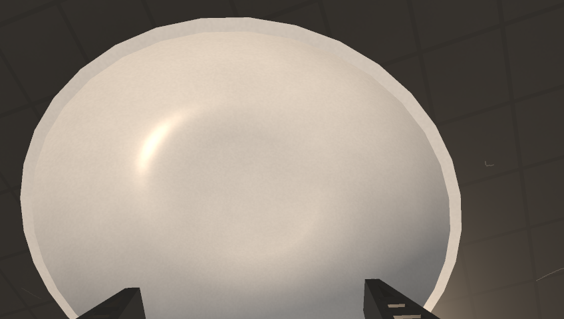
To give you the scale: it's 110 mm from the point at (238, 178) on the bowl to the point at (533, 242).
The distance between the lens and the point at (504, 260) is 147 mm.
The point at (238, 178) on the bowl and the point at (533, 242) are 110 mm apart.
